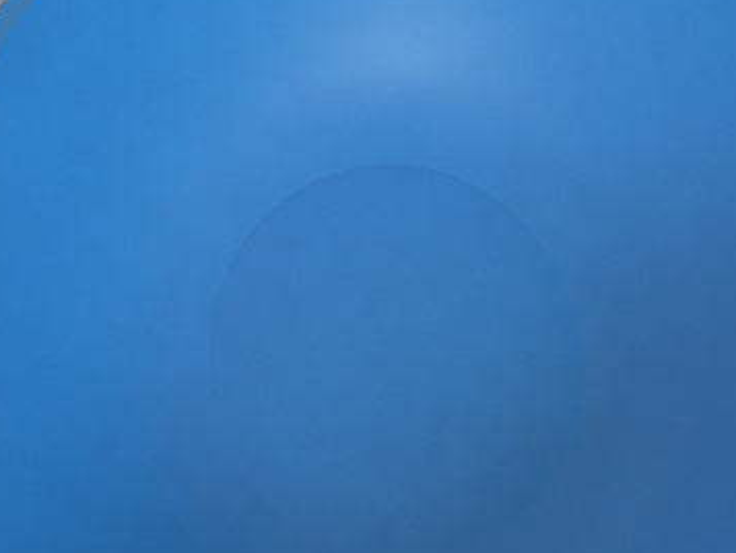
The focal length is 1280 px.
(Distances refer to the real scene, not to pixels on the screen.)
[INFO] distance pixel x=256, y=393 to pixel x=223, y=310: 1.6 centimeters.
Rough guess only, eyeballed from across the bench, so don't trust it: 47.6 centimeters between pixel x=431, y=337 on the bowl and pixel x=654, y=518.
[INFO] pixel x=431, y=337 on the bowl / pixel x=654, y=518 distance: 5.5 centimeters.
